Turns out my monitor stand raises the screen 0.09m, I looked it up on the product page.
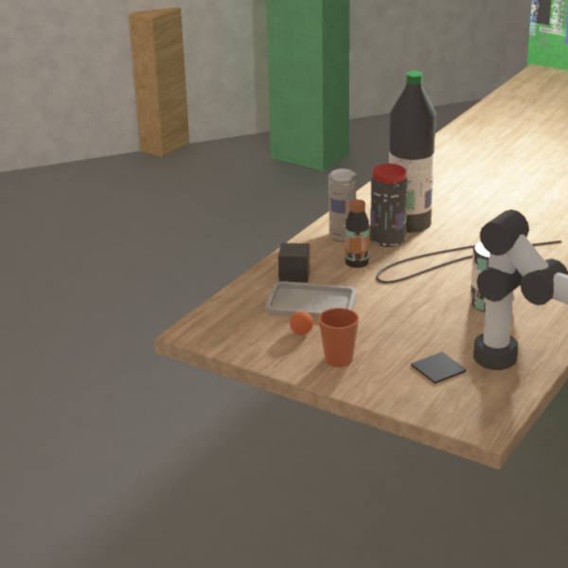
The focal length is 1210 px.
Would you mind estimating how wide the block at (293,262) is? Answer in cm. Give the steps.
Depth ≈ 218.1 cm
Edge pixels: (278, 262), (310, 262)
Span in pixels = 310 − 278 = 32 px
True span = depth × span in pixels / focal length = 218.1 × 32 / 1210 = 5.8 cm
